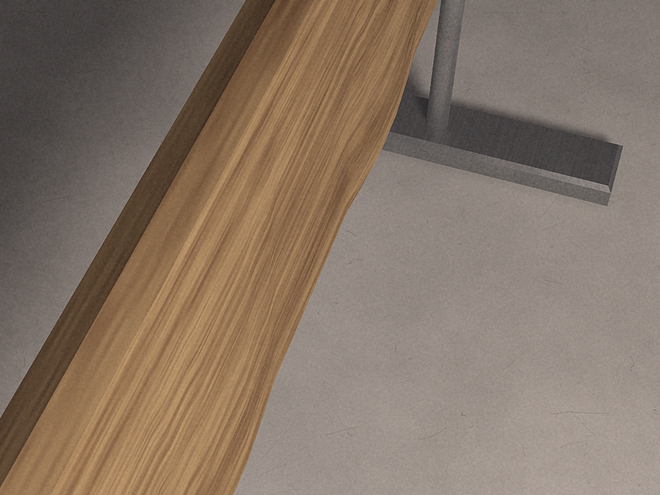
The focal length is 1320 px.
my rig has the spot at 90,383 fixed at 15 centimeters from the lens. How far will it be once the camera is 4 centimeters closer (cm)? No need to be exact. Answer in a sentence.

Going by the figure you gave, it's 11 centimeters.

